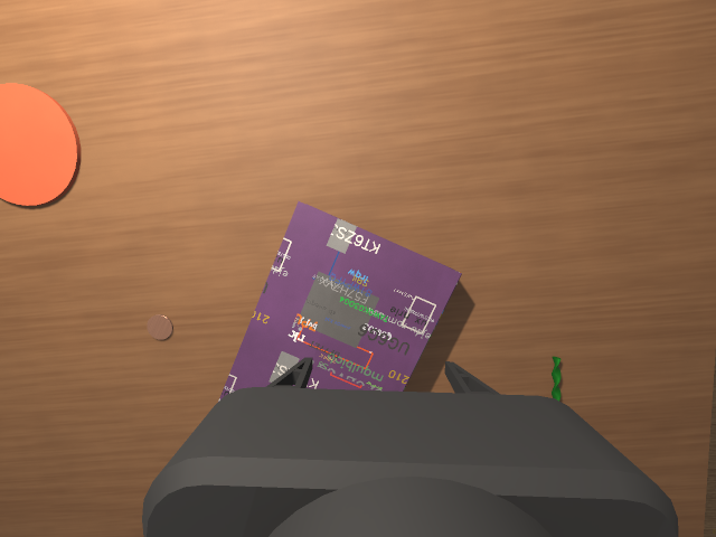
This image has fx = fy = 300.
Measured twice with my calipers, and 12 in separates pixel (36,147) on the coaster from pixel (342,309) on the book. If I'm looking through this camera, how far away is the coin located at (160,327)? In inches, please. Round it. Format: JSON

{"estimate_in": 11}

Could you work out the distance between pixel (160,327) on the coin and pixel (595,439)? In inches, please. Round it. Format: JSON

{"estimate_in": 13}

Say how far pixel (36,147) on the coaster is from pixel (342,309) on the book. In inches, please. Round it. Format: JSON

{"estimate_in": 12}

